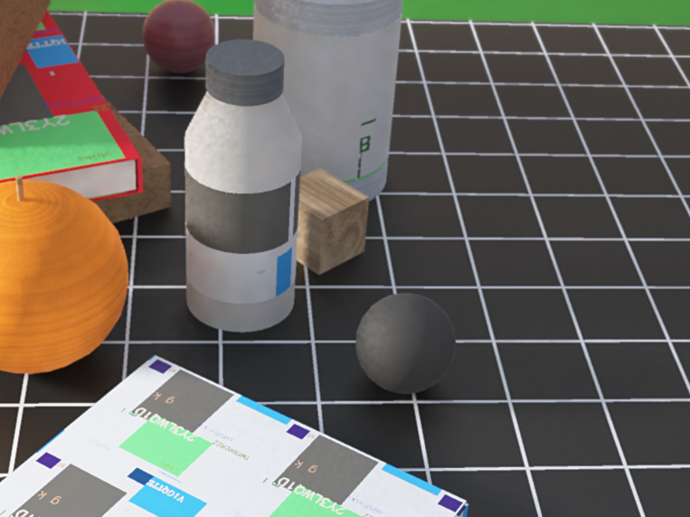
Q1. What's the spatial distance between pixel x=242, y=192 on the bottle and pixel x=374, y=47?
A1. approx 116 mm

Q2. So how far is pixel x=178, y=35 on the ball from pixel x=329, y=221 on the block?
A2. Straight line: 186 mm.

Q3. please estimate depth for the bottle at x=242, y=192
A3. It's 532 mm away.

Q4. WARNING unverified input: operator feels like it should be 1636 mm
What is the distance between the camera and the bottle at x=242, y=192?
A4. Looks like 532 mm.

